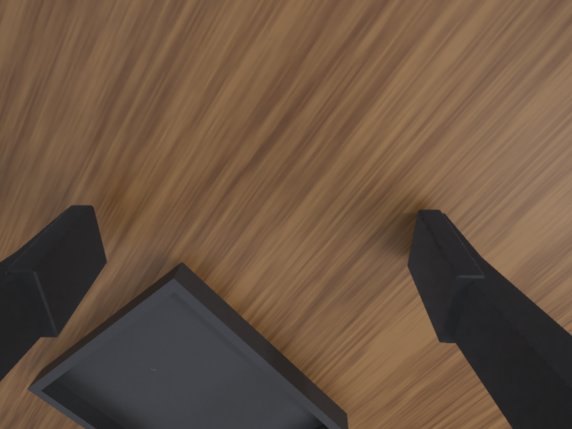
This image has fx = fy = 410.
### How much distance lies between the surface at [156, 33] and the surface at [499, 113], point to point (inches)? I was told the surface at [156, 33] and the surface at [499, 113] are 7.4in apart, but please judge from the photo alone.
About 4in

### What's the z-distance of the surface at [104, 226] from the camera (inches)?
About 5.7in

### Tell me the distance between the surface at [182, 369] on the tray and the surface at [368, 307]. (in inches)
About 3.2in

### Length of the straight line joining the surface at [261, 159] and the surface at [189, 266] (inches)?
About 2in

